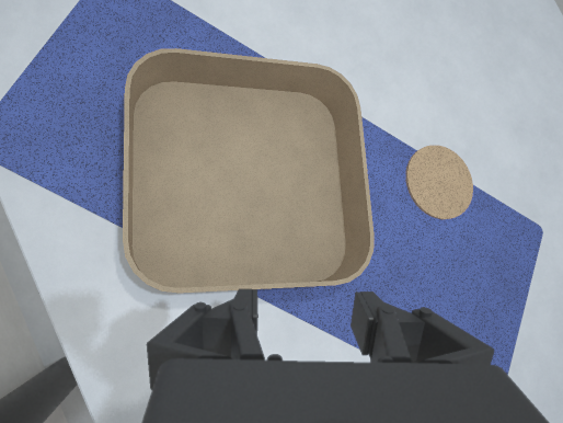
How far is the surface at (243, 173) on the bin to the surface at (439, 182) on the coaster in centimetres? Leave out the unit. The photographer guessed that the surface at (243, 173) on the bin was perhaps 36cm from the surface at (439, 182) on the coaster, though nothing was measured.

26

